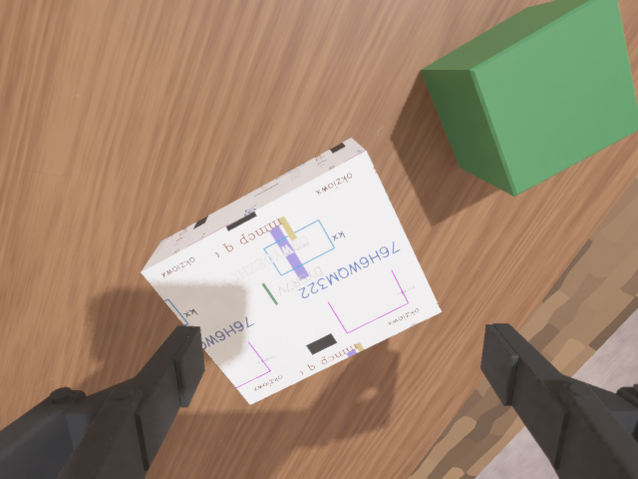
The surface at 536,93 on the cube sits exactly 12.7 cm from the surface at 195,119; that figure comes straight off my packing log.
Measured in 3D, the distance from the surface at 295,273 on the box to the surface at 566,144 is 10.8 cm.
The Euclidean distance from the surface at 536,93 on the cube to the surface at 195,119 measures 12.7 cm.
